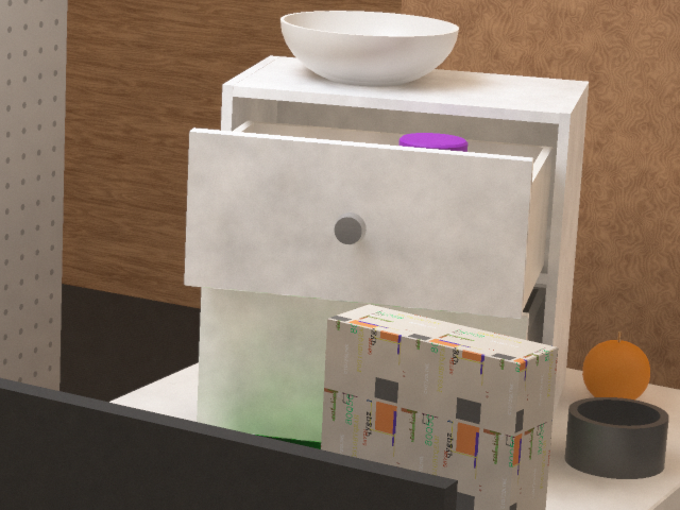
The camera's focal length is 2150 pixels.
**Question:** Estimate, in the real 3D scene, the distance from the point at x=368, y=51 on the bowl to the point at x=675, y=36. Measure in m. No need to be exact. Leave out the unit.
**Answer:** 0.5

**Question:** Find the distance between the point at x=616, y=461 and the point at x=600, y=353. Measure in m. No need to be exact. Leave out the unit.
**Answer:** 0.2

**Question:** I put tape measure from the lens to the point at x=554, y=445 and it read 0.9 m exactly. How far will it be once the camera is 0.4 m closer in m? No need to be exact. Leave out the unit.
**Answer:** 0.5

